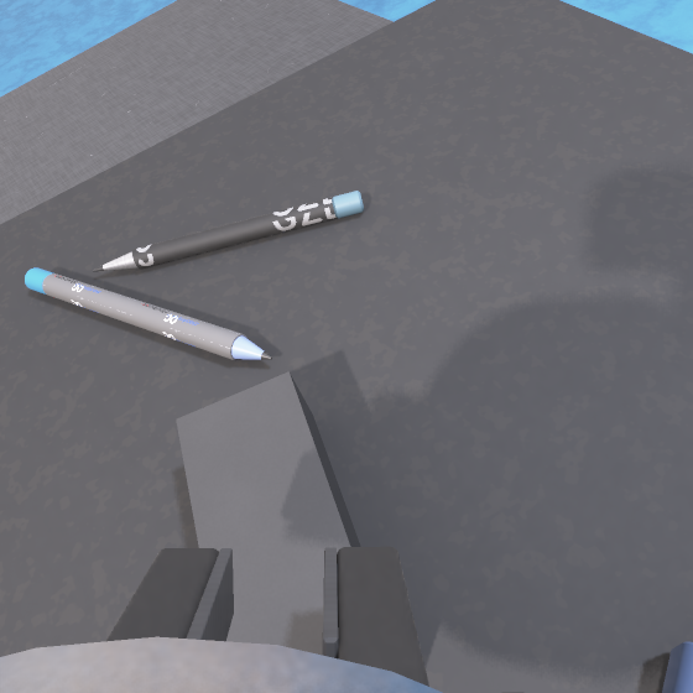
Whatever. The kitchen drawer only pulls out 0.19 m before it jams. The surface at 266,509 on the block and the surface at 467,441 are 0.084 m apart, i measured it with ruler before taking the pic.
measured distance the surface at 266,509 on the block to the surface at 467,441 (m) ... 0.084
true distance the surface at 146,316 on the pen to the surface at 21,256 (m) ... 0.136
